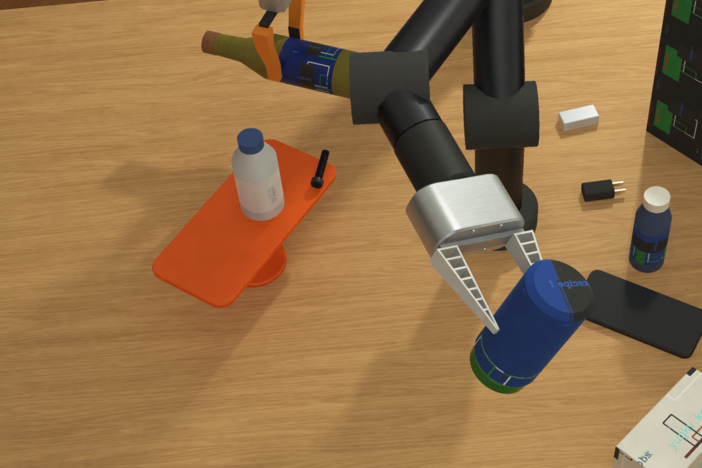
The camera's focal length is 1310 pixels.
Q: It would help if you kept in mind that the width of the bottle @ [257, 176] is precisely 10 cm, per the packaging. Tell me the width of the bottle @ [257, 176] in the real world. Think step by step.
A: Actual size ≈ 10.0 cm, as given
There's nothing to calculate: the width is 10.0 cm.
